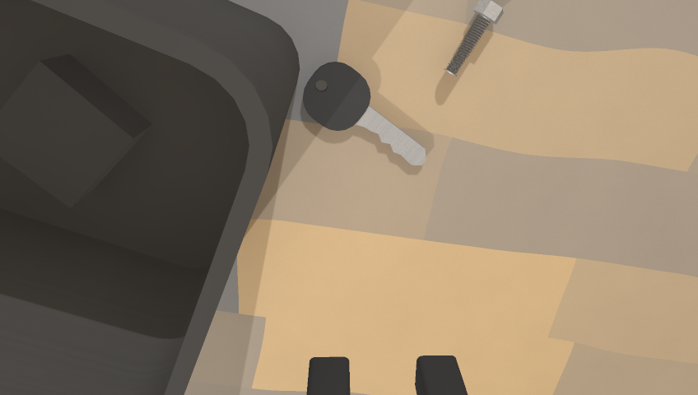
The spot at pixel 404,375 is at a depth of 8.3 inches.
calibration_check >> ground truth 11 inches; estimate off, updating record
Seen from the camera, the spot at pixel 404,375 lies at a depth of 11 inches.
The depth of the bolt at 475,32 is 7.8 inches.
